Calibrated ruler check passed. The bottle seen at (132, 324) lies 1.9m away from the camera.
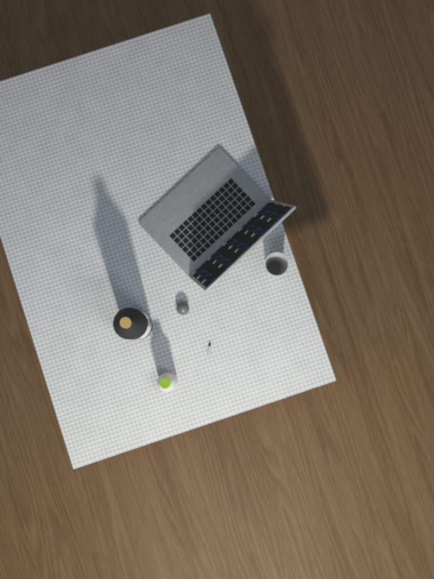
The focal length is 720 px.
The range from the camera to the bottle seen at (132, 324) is 1.9m.
